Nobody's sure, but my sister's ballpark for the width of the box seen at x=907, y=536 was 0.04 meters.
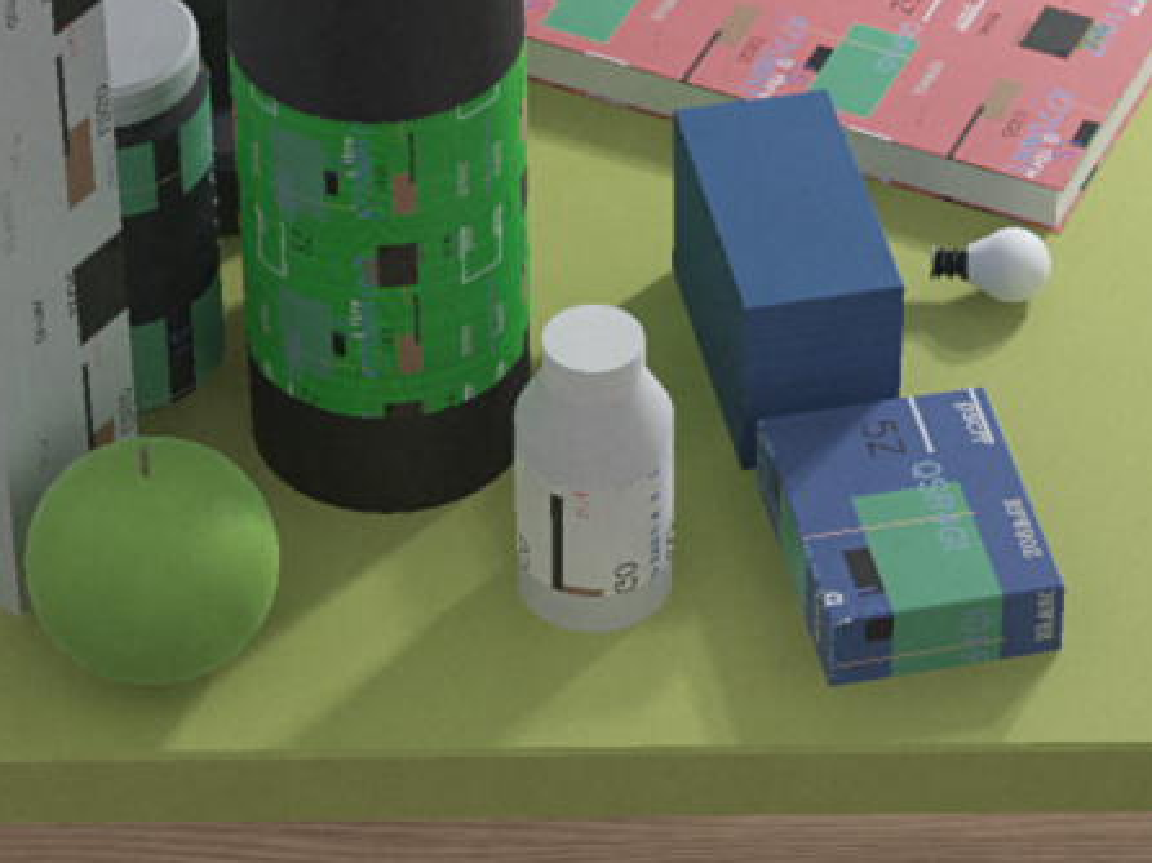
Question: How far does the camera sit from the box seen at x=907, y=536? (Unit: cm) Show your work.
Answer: Physical span ≈ 7.7 cm
Opposite edges: (785, 555), (1035, 515)
Span in the image = √((1035 - 785)² + (555 - 515)²) = 253 px
Focal length ≈ 5610 px
Distance from the camera = focal length · physical span / span in the image = 5610 · 7.7 / 253 = 170.7 cm
